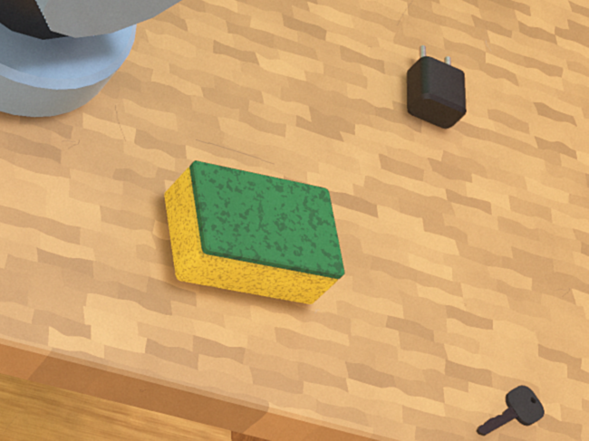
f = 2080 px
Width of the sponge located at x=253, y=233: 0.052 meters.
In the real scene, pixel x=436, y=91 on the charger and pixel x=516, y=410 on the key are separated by 0.165 meters, point to point.
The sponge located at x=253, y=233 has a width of 0.052 meters.
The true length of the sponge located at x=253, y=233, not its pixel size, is 0.077 meters.
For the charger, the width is 0.031 meters.
